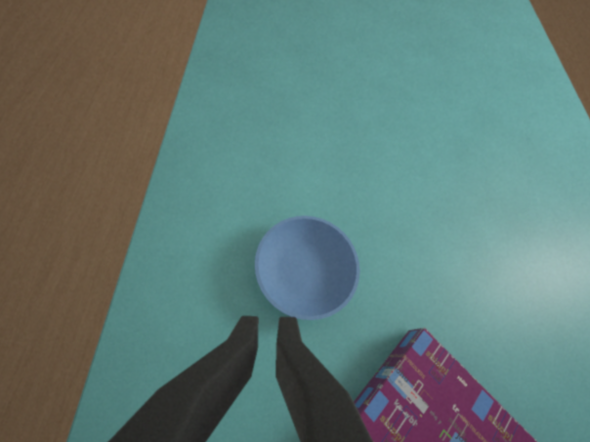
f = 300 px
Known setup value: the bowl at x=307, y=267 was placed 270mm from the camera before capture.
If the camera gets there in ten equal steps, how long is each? 27mm
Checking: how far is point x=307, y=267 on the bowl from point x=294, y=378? 178mm
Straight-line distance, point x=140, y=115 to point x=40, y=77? 513mm
